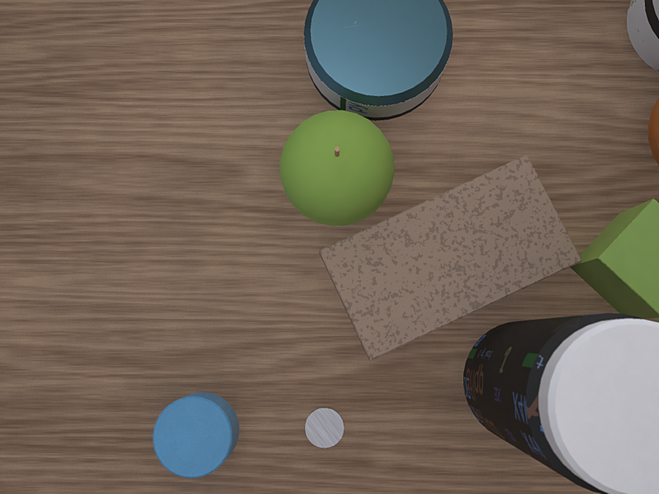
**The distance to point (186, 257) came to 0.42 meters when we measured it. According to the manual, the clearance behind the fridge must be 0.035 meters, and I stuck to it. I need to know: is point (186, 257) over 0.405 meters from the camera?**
Yes.

